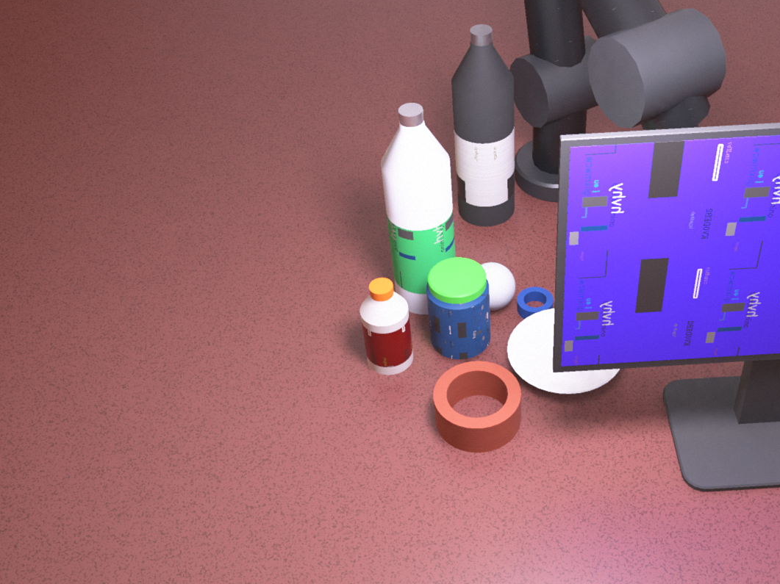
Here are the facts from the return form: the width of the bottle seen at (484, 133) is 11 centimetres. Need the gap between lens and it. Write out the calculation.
True size ~ 11.0 cm (from the question)
Endpoints: (453, 126), (513, 125)
Apparent size = sqrt((513 - 453)**2 + (126 - 125)**2) = 60 px
Focal length ~ 1010 px
Depth = focal length * true size / apparent size = 1010 * 11.0 / 60 = 185.2 cm
